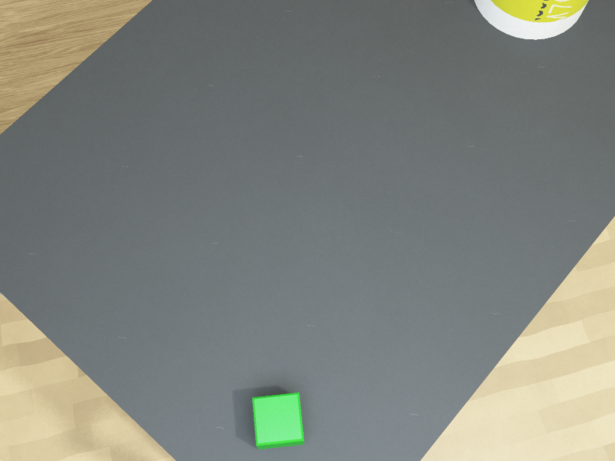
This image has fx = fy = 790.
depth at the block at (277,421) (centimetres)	33
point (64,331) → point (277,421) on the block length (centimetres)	11
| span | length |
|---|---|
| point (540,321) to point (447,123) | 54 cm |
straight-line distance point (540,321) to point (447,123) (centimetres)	54
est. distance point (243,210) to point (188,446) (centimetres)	11
